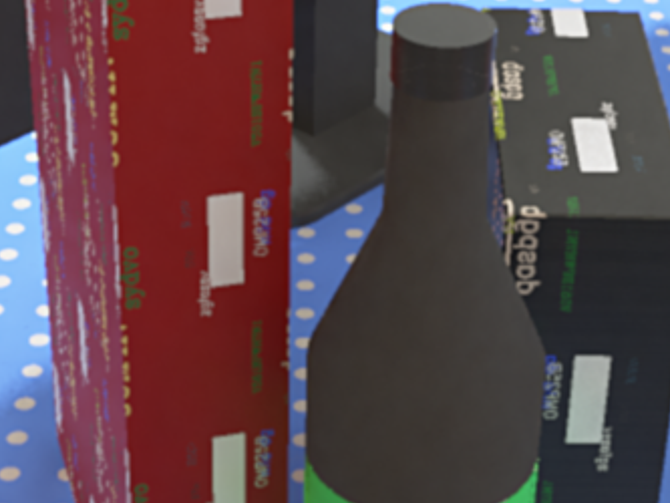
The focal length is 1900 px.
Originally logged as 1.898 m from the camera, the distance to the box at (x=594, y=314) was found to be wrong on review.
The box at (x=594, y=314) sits 0.643 m from the camera.
